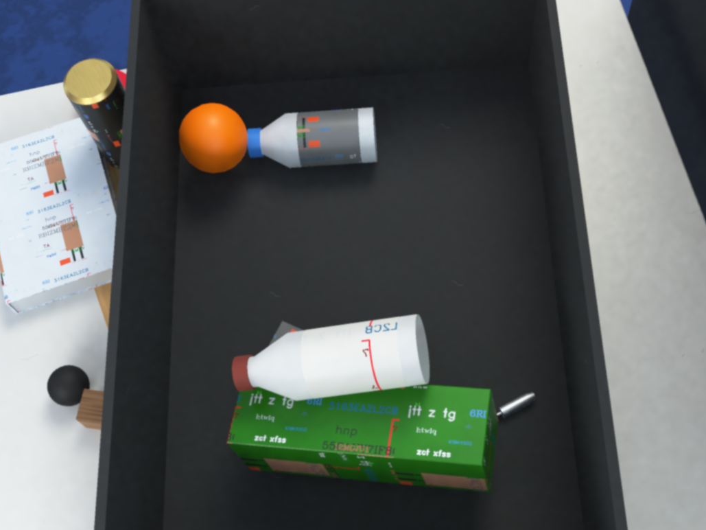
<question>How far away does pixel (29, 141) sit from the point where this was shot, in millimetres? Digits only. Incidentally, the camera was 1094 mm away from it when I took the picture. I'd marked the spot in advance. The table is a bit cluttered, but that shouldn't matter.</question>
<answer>1094</answer>
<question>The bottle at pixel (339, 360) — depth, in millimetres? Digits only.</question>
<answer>823</answer>
